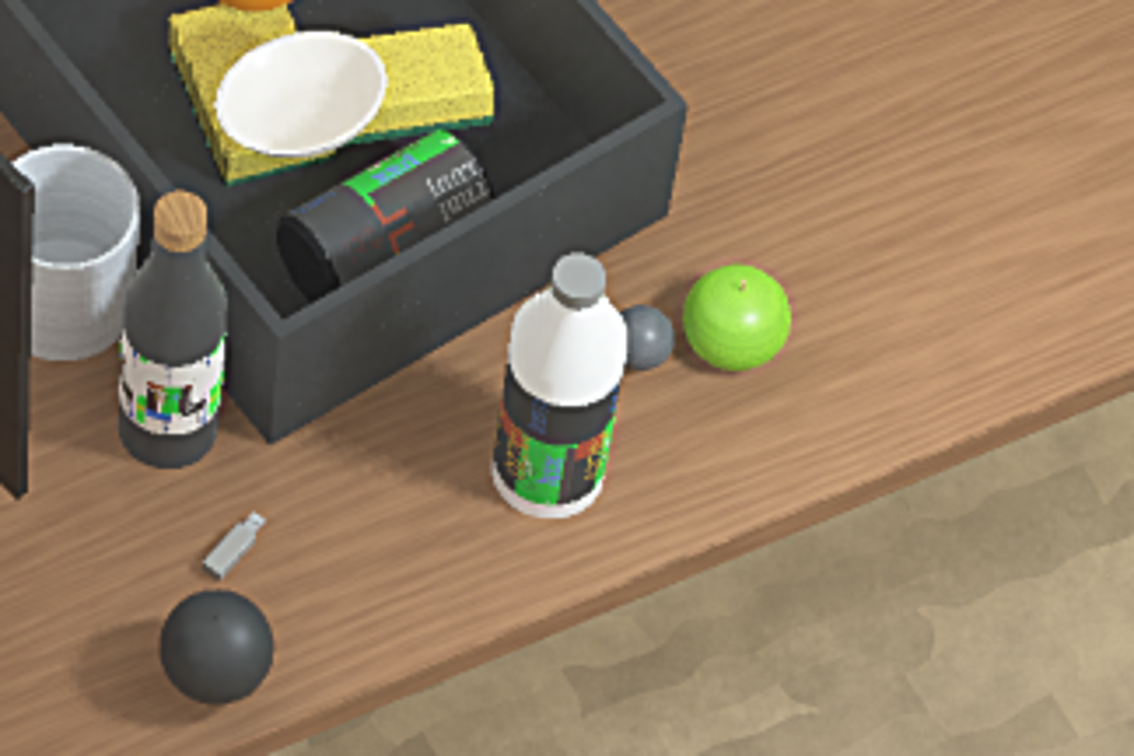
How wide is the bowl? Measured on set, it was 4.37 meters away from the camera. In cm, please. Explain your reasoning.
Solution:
Distance ≈ 437.0 cm (your figure)
Edge pixels: (218, 94), (383, 94)
Apparent span = 383 − 218 = 165 px
Focal length ≈ 5790 px
Physical span = distance × apparent span ÷ focal length = 437.0 × 165 ÷ 5790 = 12.5 cm
